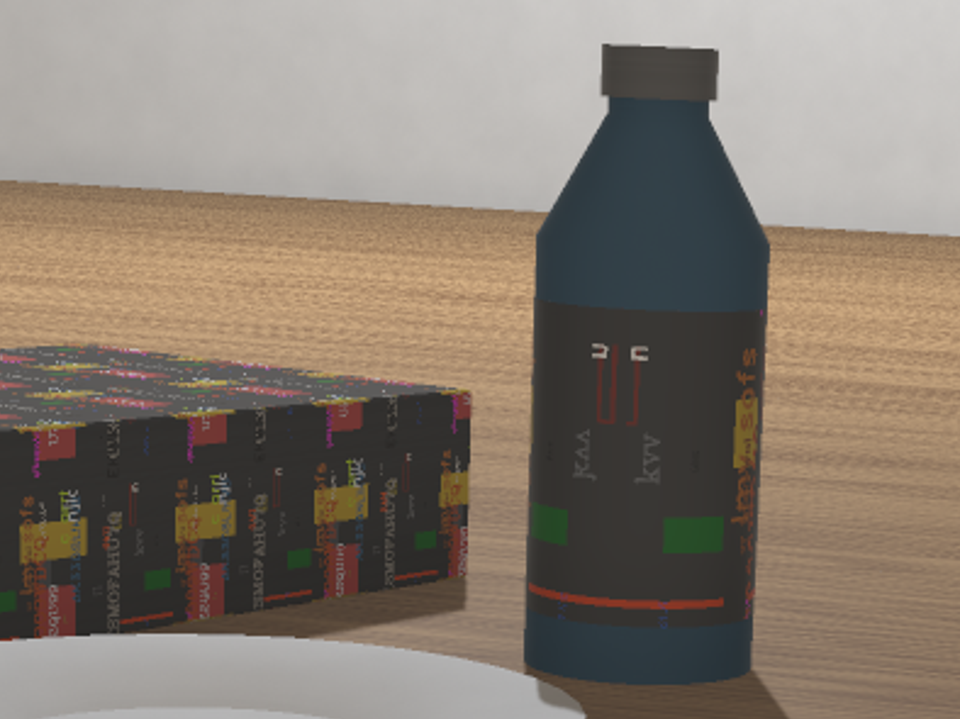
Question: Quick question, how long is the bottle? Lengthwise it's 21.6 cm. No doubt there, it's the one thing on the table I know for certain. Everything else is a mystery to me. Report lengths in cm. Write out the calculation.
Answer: True size ~ 21.6 cm (your figure)
So the length is 21.6 cm.
